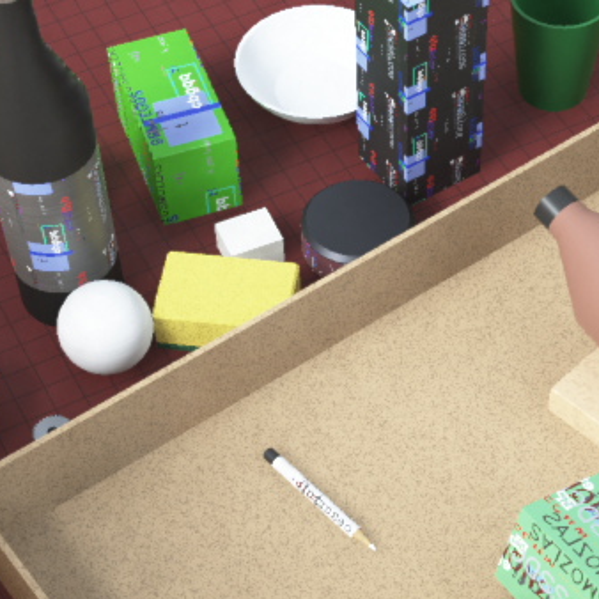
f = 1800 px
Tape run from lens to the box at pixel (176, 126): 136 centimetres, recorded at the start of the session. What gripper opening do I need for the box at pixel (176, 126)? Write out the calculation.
Distance from the camera ~ 136.0 cm (as stated)
Opposite edges: (132, 143), (220, 107)
Span in pixels = sqrt((220 - 132)**2 + (143 - 107)**2) = 95 px
Actual span = distance from the camera * span in pixels / focal length = 136.0 * 95 / 1800 = 7.2 cm
